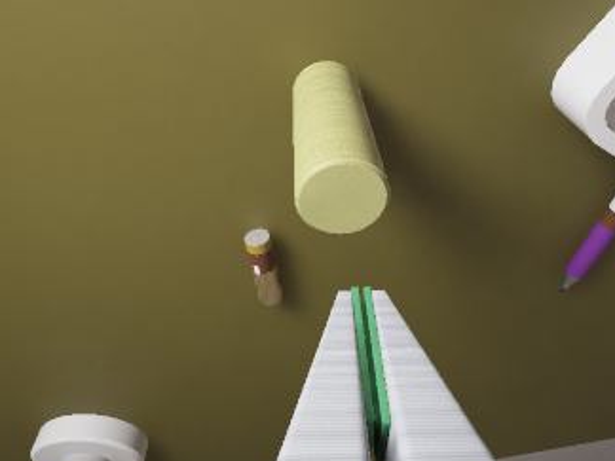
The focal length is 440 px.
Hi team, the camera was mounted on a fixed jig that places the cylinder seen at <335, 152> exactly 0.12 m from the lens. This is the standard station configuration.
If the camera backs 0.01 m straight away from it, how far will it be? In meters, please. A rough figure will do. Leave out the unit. 0.13
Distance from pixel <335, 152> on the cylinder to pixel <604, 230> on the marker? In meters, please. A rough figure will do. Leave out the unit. 0.18
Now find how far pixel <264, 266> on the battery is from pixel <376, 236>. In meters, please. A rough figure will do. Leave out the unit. 0.06
